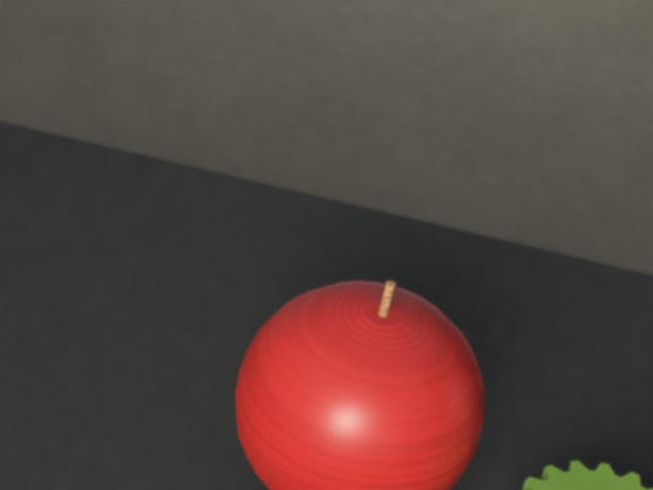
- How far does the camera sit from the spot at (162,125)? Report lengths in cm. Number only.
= 176
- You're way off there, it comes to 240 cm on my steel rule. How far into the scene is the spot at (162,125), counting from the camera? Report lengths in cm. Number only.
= 240
